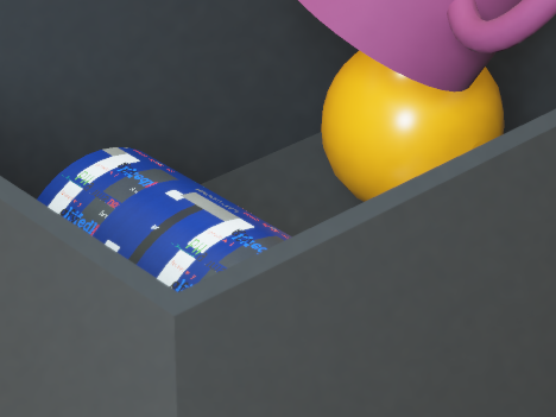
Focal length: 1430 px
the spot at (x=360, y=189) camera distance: 0.53 metres.
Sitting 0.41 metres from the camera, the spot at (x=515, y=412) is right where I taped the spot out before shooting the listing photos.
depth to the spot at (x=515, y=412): 0.41 metres.
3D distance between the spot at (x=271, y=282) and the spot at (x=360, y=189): 0.23 metres.
